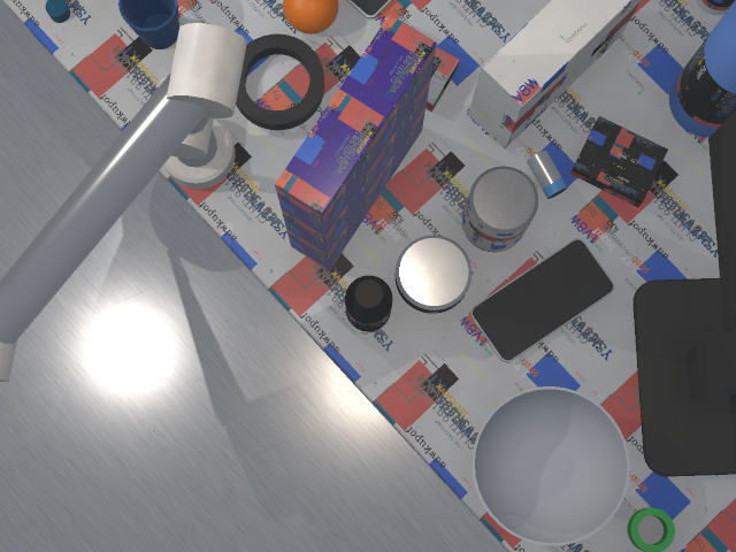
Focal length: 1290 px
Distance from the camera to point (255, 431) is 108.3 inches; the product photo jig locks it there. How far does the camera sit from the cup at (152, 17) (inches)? Depth: 75 inches.
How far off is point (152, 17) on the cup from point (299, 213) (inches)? I get 20.3 inches.
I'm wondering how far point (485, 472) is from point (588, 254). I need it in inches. Straight line: 13.6 inches.
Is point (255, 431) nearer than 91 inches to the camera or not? No
